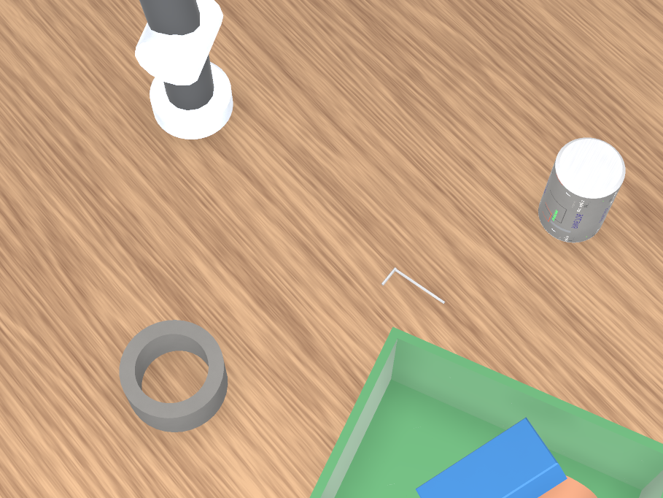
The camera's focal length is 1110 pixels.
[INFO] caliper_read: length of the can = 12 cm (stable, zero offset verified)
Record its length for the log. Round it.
12 cm
